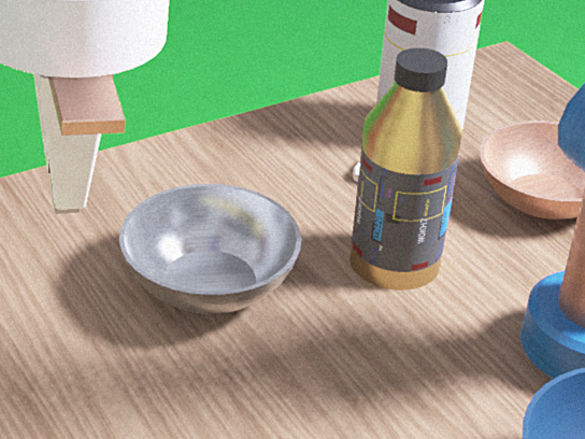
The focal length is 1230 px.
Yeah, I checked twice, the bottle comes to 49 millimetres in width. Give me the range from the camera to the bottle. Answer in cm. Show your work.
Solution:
Real span = 4.9 cm (as stated)
Edges: (360, 162), (455, 175)
Span in pixels = sqrt((455 - 360)^2 + (175 - 162)^2) = 96 px
Distance = focal length * real span / span in pixels = 1230 * 4.9 / 96 = 62.8 cm
